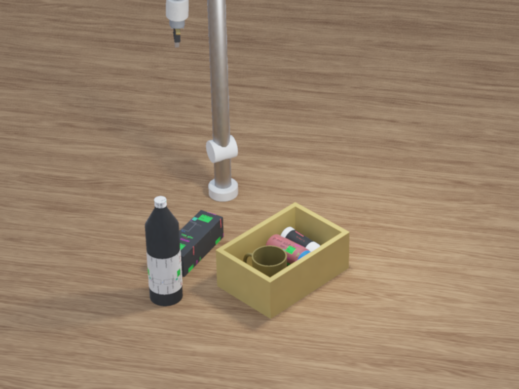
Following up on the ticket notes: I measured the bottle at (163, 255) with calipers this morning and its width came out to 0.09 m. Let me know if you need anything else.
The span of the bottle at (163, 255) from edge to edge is 0.09 m.
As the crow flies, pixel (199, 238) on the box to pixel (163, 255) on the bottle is 0.25 m.
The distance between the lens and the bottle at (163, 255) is 4.37 m.
